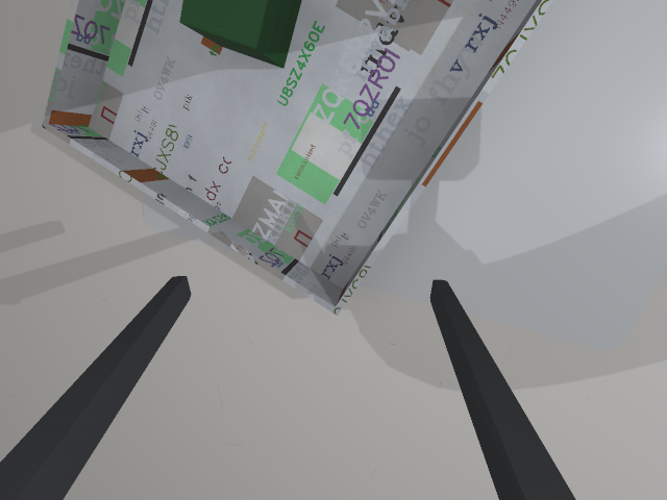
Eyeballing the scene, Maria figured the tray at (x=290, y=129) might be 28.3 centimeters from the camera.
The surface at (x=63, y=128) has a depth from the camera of 22.1 centimeters.
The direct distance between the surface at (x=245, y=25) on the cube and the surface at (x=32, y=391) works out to 39.2 centimeters.
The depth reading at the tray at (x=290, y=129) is 21.7 centimeters.
